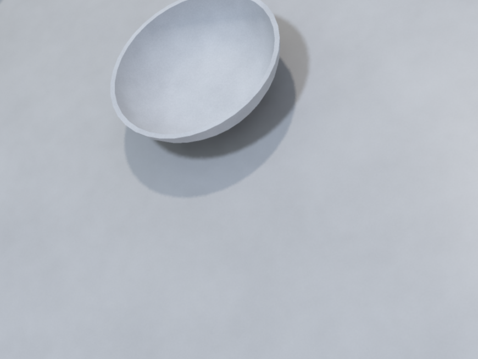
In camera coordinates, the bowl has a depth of 71 cm.
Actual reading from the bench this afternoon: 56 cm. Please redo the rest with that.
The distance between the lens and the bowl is 56 cm.
